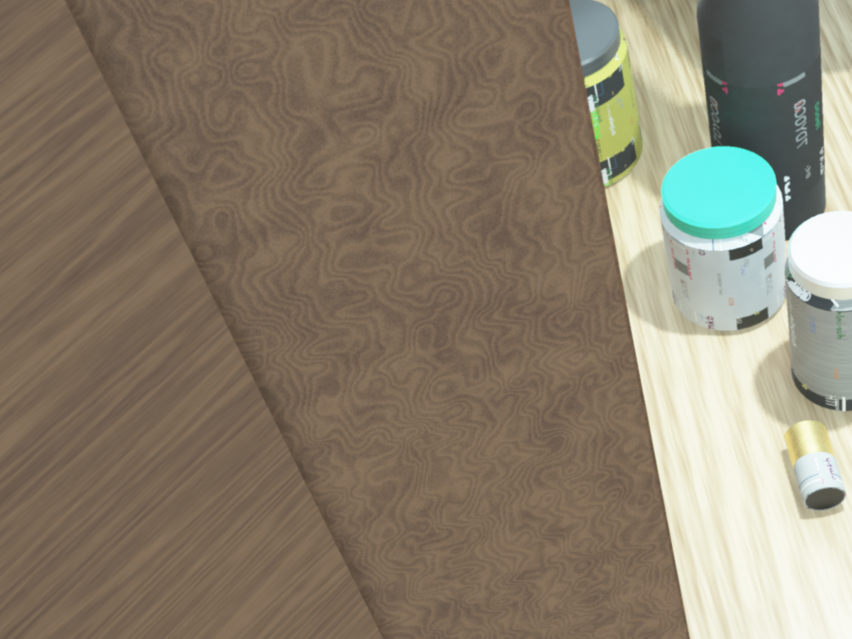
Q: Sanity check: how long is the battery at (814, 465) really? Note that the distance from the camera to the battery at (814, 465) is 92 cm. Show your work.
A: Depth = 92.0 cm (from the question)
Edges: (801, 421), (828, 509)
Size in the image = √((828 - 801)² + (509 - 421)²) = 92 px
Focal length ≈ 1500 px
True size = depth · size in the image / focal length = 92.0 · 92 / 1500 = 5.6 cm
